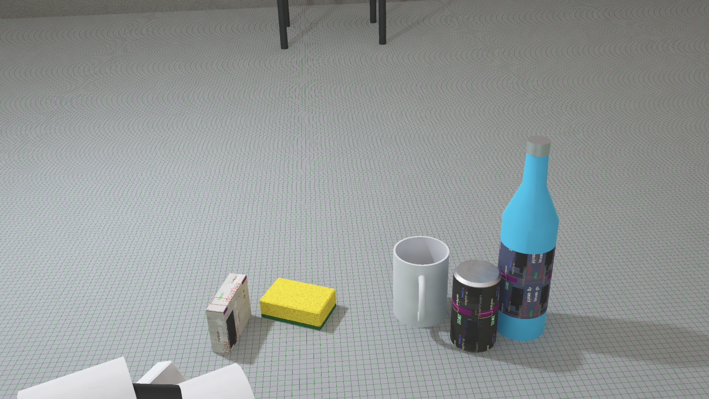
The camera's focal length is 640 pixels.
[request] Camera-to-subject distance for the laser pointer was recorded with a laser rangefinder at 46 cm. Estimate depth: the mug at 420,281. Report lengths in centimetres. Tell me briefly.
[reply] Looks like 91.3 cm.
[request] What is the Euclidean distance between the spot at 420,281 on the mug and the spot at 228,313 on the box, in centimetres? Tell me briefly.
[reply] Roughly 27.8 cm.
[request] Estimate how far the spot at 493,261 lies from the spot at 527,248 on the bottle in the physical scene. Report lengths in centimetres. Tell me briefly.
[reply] Close to 26.3 cm.
